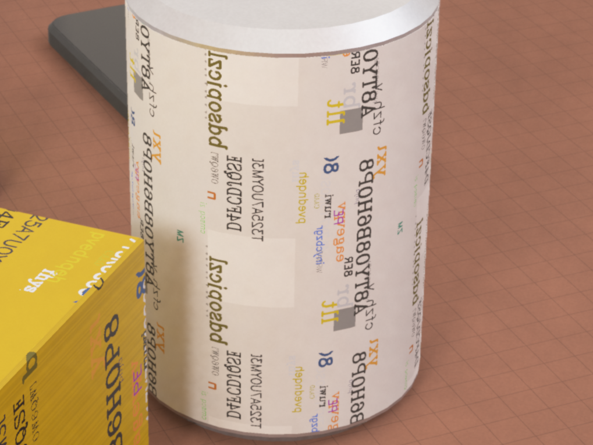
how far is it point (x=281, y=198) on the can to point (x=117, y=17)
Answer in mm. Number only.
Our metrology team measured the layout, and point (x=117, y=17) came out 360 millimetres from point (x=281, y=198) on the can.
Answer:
360
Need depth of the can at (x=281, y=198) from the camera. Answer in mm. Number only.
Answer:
614
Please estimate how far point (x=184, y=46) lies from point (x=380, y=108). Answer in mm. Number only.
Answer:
64
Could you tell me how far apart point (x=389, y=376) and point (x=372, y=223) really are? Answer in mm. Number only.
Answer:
64
